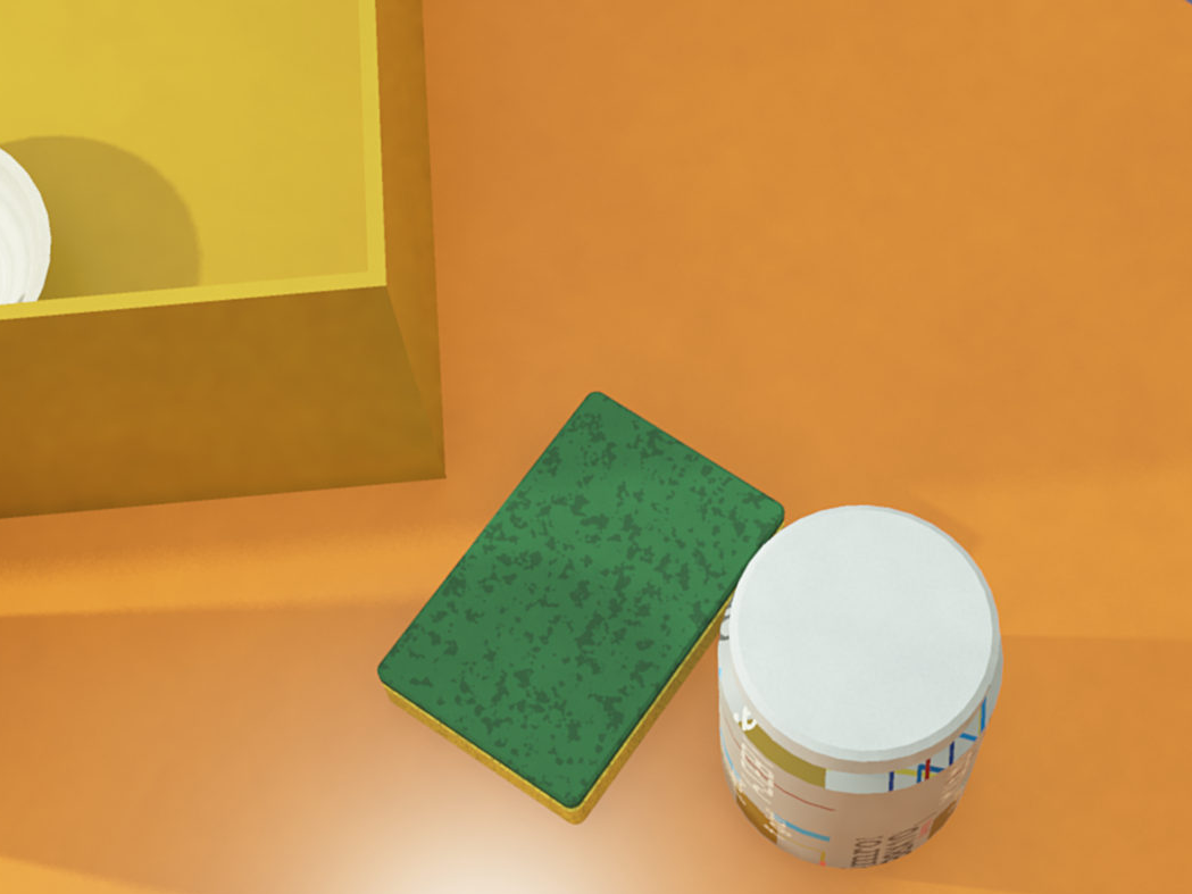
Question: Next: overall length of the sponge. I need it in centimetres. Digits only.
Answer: 10.5

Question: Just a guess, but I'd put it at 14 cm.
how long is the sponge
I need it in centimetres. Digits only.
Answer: 10.5

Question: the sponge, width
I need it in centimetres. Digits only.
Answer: 7

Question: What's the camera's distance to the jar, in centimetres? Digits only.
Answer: 50.9

